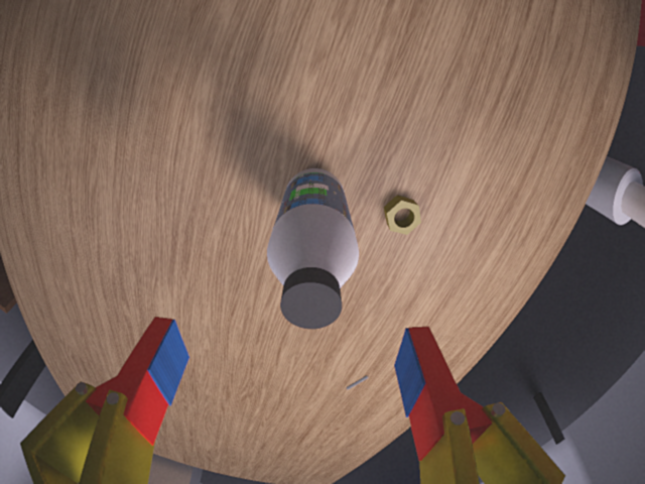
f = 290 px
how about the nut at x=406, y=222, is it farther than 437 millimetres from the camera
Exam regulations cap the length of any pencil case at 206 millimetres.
No
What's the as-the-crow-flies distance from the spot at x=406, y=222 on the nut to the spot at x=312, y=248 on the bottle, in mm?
Straight line: 159 millimetres.
